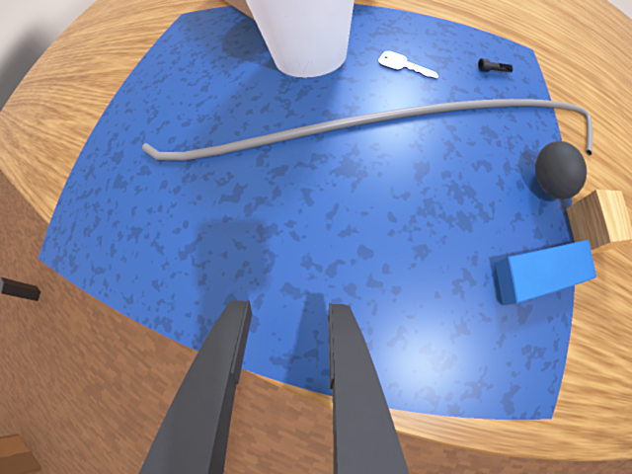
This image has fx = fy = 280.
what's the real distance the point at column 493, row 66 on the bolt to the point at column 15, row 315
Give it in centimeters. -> around 214.4cm
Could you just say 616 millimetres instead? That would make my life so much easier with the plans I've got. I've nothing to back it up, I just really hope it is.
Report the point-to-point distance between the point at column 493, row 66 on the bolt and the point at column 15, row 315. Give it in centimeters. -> around 214.4cm
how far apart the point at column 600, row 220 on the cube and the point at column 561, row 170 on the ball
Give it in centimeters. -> around 4.3cm
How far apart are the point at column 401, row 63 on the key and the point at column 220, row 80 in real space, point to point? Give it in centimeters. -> around 15.3cm
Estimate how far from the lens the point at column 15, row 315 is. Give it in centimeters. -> around 93.7cm
